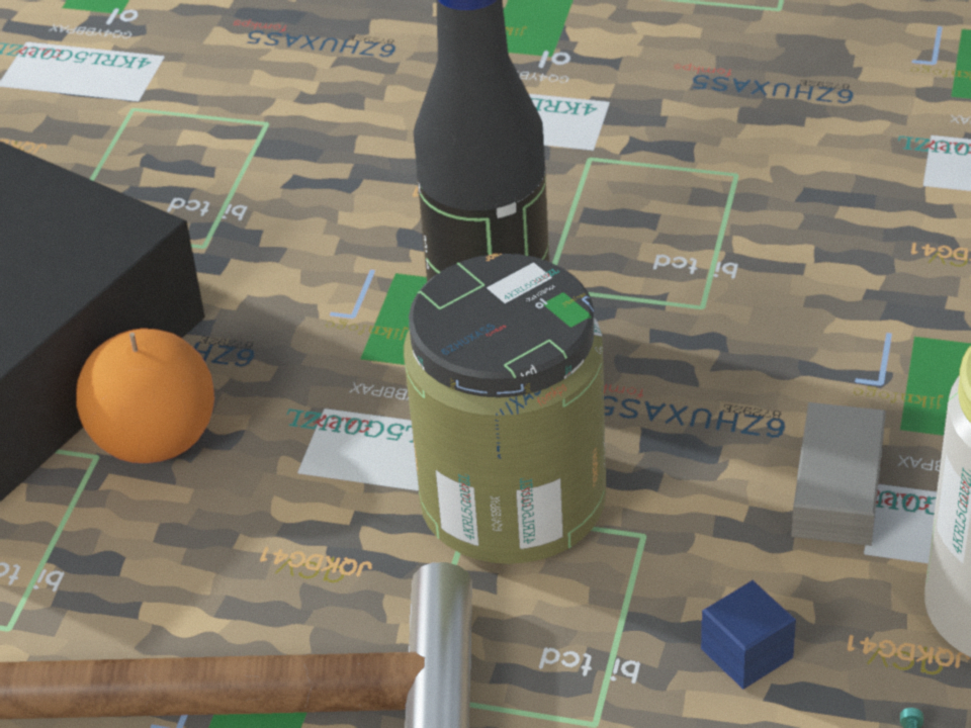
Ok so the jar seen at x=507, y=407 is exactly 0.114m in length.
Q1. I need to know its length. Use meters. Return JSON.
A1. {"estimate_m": 0.114}

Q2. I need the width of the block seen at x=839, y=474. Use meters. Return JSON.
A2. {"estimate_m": 0.03}

